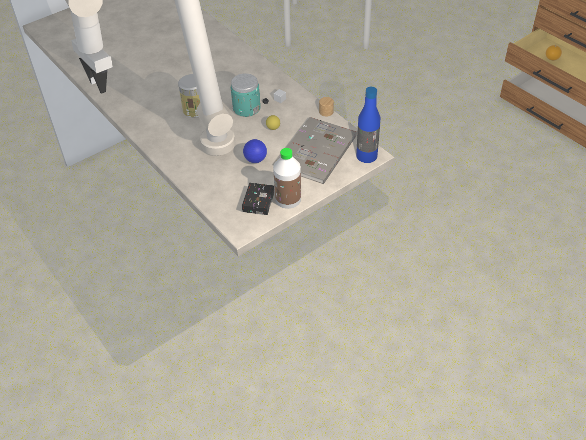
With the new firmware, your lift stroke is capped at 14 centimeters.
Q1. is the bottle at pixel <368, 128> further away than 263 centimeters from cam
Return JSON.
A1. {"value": false}

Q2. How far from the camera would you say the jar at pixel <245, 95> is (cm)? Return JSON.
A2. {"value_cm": 215}

